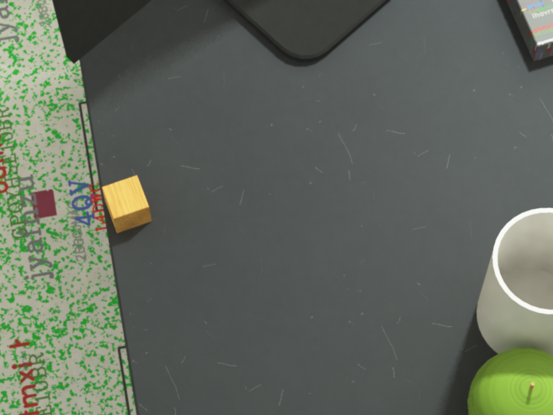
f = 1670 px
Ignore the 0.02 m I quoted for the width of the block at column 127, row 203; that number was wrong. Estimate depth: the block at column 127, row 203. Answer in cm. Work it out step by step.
Physical span ≈ 2.9 cm
Endpoints: (109, 210), (145, 197)
Apparent span = sqrt((145 - 109)^2 + (210 - 197)^2) = 38 px
Depth = focal length * physical span / apparent span = 1670 * 2.9 / 38 = 127.4 cm
